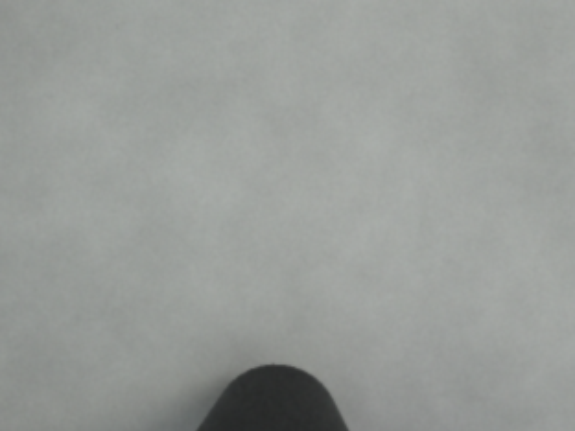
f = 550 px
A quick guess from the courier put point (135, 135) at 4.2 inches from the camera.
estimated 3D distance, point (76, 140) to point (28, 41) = 1.9 inches.
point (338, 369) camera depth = 10.4 inches.
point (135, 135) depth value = 10 inches.
